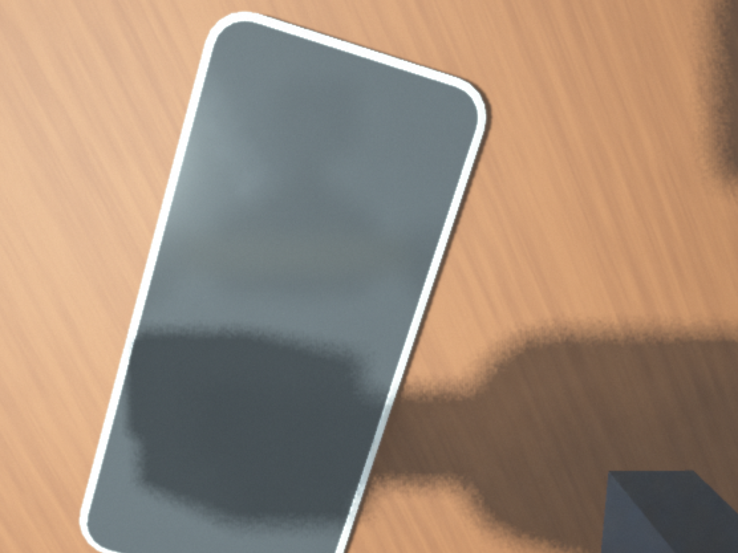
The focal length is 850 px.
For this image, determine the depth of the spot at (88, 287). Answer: About 213 mm.
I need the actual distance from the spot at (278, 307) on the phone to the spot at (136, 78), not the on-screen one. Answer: About 65 mm.
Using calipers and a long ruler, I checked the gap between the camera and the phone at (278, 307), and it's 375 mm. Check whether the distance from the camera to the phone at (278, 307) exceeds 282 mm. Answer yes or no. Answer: Yes.
